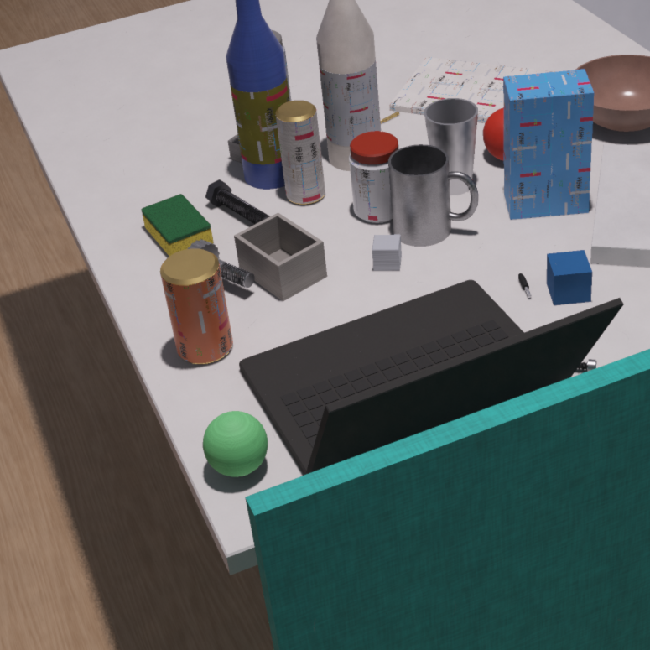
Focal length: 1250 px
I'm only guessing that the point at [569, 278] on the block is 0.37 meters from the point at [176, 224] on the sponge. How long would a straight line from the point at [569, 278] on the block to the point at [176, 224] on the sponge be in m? 0.51 meters
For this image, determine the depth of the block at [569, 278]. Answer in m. 1.43 meters
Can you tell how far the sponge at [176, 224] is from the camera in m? 1.6 meters
